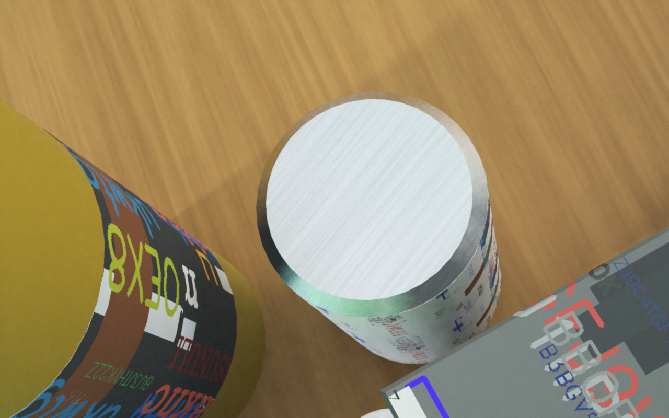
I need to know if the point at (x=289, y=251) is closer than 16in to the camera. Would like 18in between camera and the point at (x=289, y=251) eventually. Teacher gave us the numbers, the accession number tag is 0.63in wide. yes
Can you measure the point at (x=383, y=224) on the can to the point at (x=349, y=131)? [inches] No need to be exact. 1in
